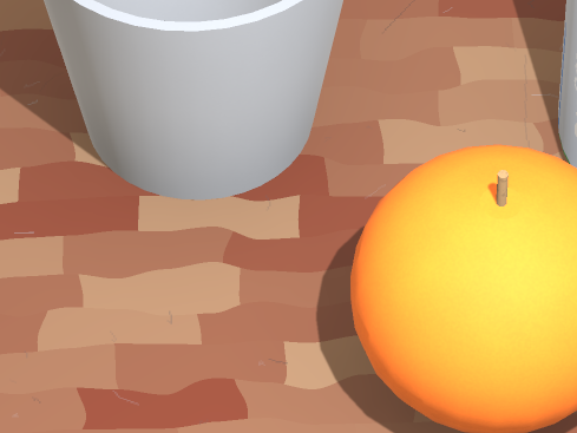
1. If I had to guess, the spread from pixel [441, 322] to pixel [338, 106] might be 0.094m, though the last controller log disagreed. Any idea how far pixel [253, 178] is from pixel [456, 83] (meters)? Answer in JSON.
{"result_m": 0.065}
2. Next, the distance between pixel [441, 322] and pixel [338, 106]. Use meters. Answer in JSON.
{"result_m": 0.126}
